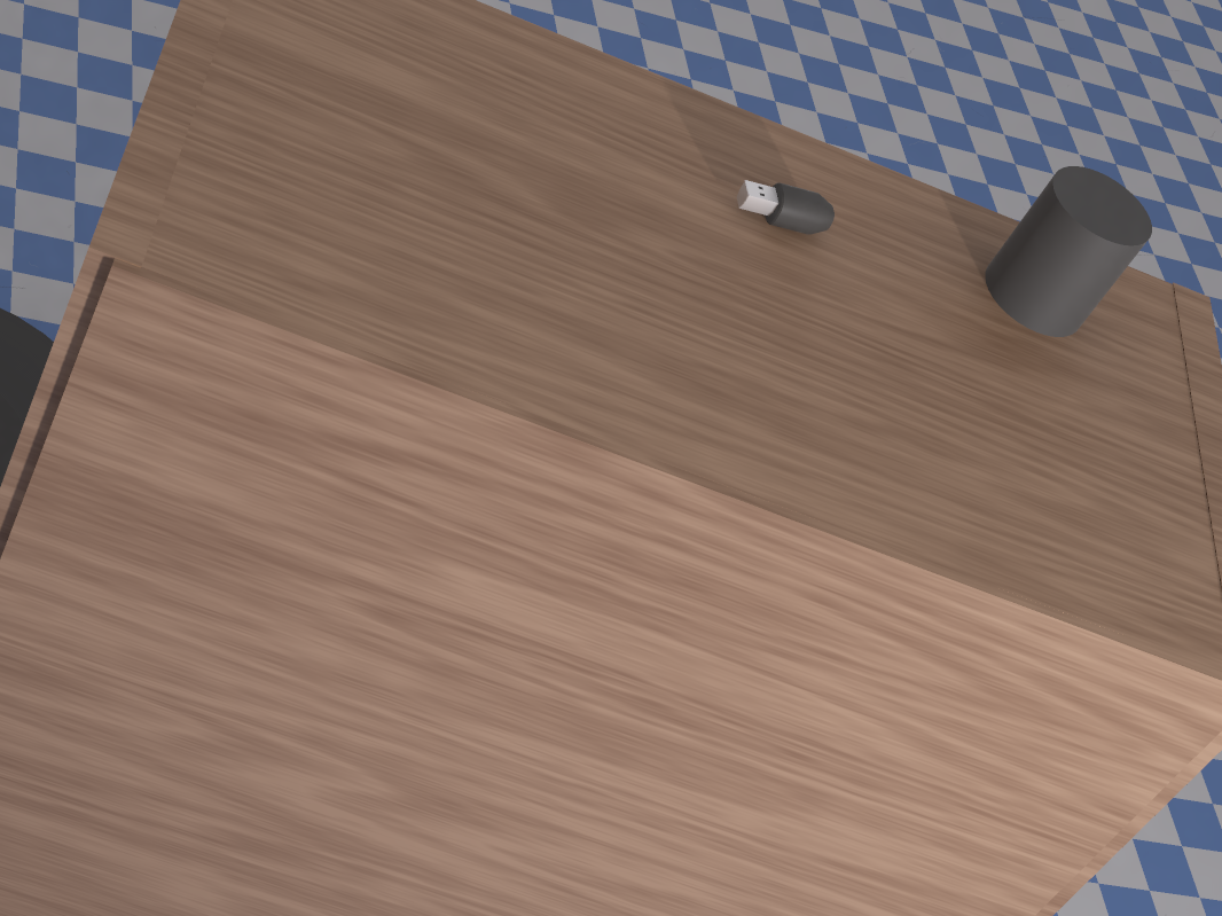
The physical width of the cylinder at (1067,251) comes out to 3.8cm.
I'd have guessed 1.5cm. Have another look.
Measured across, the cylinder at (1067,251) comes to 3.8cm.
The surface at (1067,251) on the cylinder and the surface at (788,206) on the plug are 9.9cm apart.
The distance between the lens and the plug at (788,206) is 82cm.
